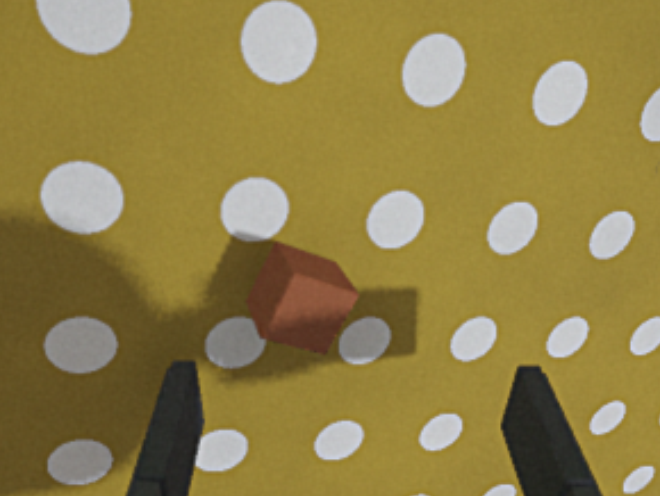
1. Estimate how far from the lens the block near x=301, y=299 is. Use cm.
11.8
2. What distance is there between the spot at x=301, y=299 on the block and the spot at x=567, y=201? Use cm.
8.1
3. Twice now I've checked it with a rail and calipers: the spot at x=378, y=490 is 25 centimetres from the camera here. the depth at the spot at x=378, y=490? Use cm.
25
